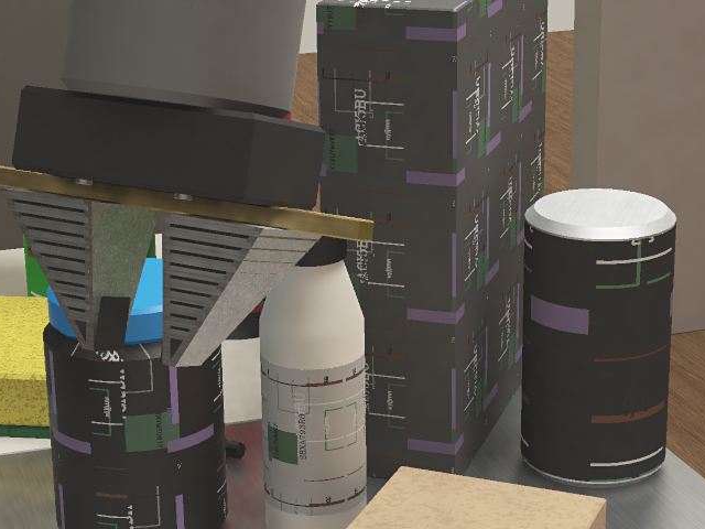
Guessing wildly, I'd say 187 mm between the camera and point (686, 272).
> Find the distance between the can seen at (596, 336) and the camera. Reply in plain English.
Around 783 mm.
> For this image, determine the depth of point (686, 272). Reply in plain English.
That's 3300 mm.
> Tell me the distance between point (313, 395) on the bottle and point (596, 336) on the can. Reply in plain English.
Roughly 131 mm.
